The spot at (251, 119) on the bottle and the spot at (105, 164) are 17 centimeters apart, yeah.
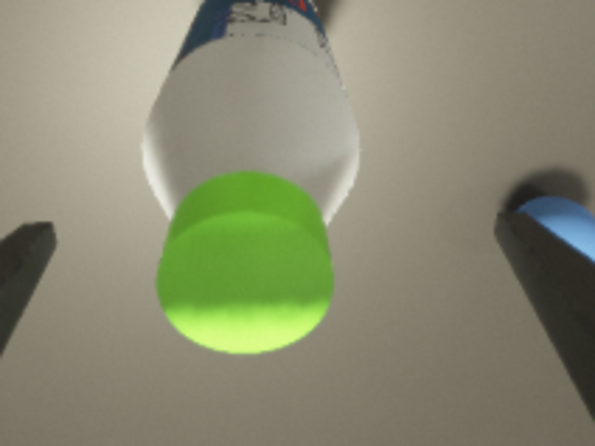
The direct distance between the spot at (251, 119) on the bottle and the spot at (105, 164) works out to 17 centimeters.
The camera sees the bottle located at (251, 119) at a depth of 11.6 centimeters.
